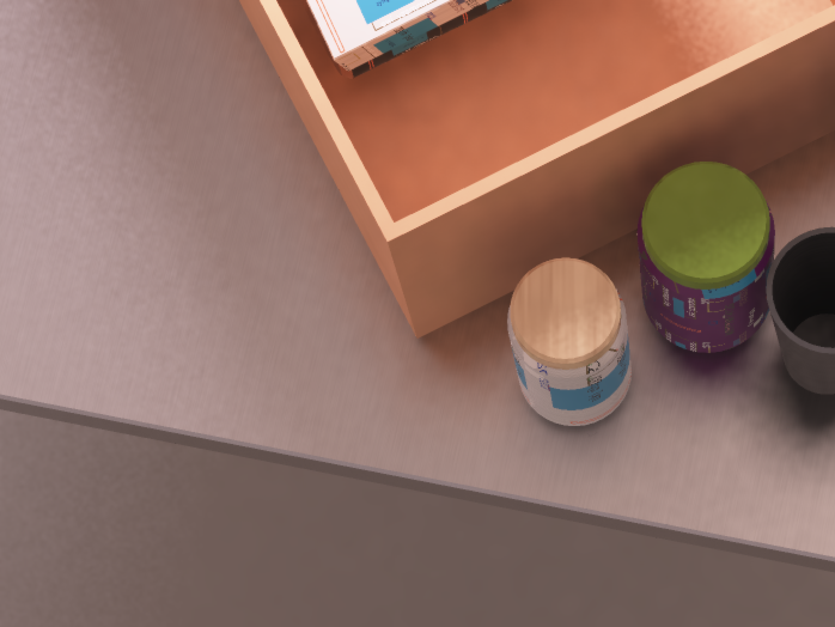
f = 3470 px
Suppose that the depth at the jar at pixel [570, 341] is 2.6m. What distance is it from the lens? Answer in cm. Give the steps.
Distance ≈ 260.0 cm (given)
There's nothing to calculate: the depth is 260.0 cm.
